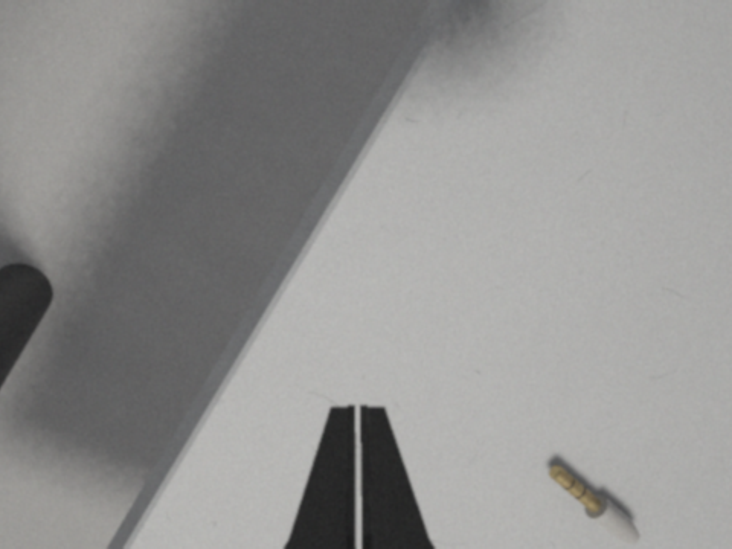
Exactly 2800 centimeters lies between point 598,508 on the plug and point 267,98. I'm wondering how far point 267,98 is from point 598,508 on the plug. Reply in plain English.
That 2800 centimeters doesn't fit this picture. I'd estimate 81.8 centimeters.
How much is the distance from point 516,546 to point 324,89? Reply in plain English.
~80.9 centimeters
